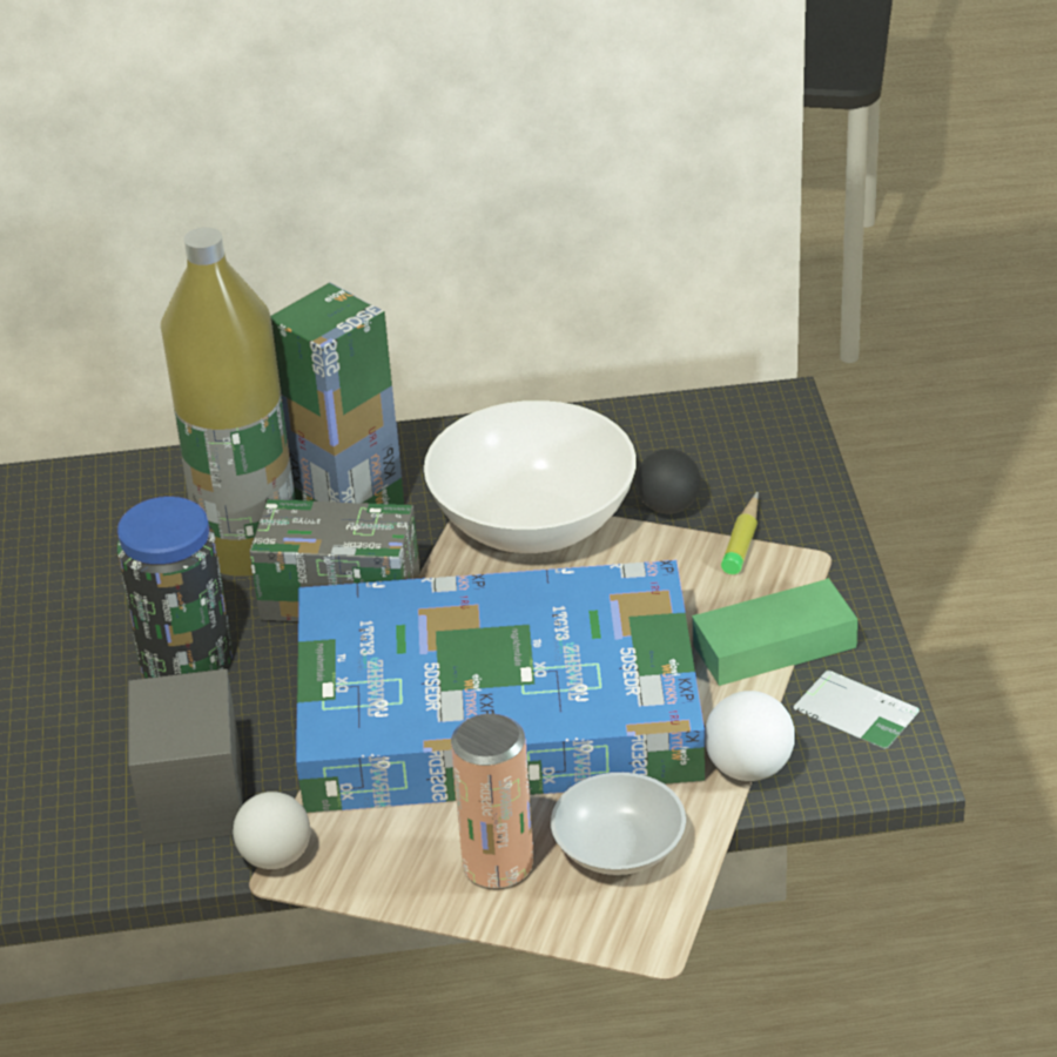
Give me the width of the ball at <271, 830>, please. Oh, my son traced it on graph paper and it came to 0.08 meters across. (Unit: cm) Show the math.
Actual size = 8.0 cm (given)
No estimate is needed, so the answer is 8.0 cm.
